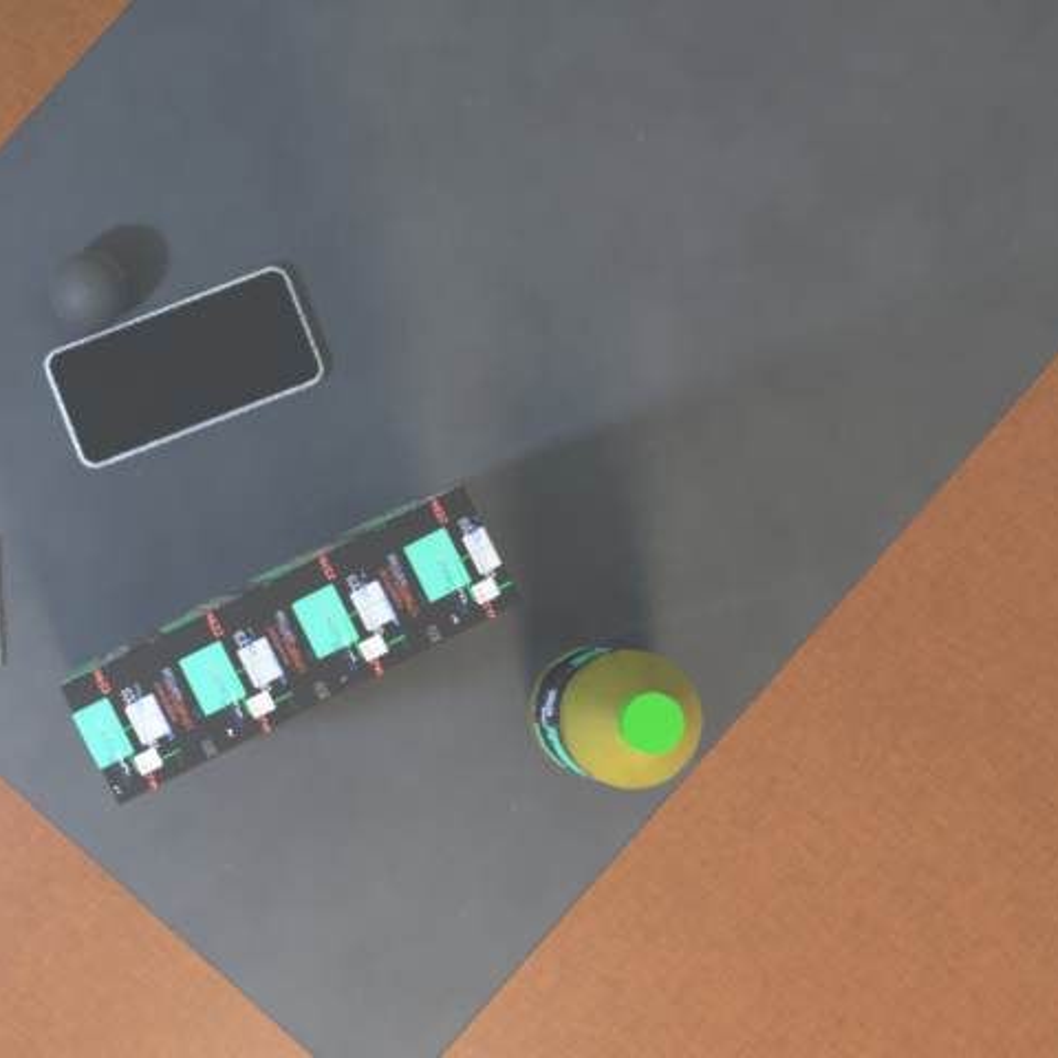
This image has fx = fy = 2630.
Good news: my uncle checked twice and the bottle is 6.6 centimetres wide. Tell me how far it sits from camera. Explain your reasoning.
Real size = 6.6 cm (your figure)
Edges: (602, 780), (628, 651)
Size in the image = sqrt((628 - 602)^2 + (780 - 651)^2) = 132 px
Distance from the camera = focal length * real size / size in the image = 2630 * 6.6 / 132 = 131.5 cm
